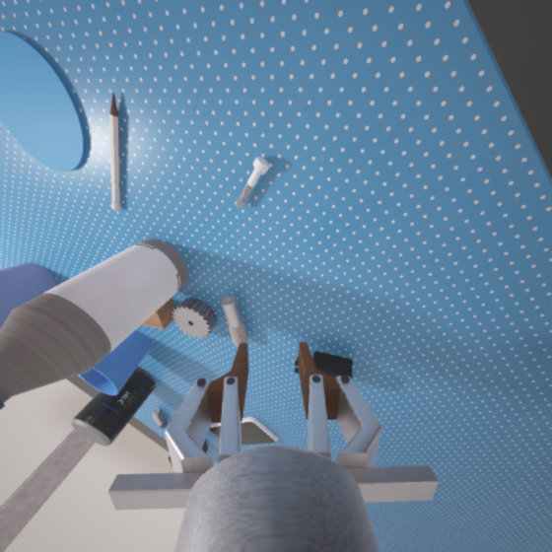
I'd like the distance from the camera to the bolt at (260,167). approximately 0.168 m
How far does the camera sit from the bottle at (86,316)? approximately 0.168 m
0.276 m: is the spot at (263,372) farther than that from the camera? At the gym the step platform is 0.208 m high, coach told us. yes
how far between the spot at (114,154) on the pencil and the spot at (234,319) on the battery approximately 0.193 m
